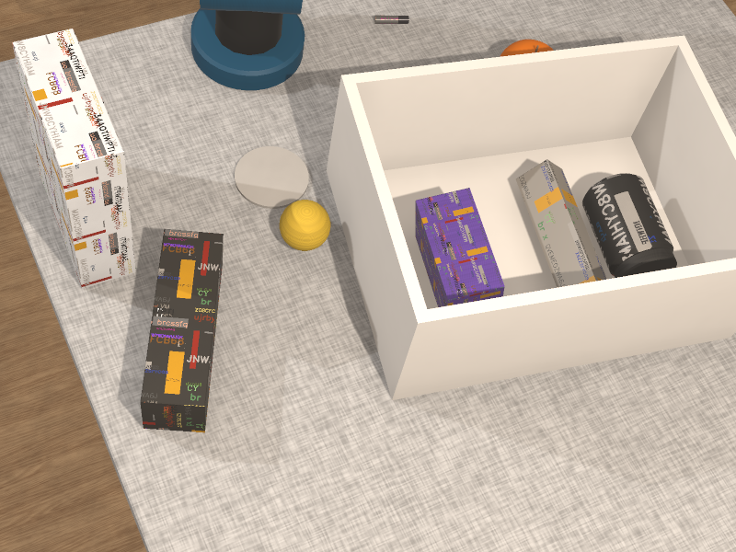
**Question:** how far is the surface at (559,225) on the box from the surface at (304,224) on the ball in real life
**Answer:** 287 millimetres

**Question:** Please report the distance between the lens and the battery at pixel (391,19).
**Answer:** 1465 millimetres

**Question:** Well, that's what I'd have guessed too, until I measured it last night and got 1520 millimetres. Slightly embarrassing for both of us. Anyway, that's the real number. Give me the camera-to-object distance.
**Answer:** 1520 millimetres

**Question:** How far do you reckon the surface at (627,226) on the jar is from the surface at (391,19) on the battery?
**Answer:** 443 millimetres

